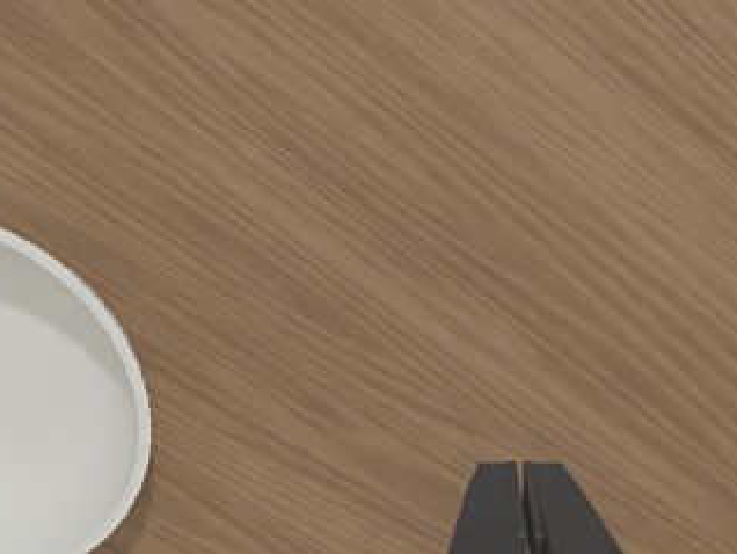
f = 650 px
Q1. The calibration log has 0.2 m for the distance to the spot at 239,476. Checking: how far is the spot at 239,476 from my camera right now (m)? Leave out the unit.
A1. 0.2

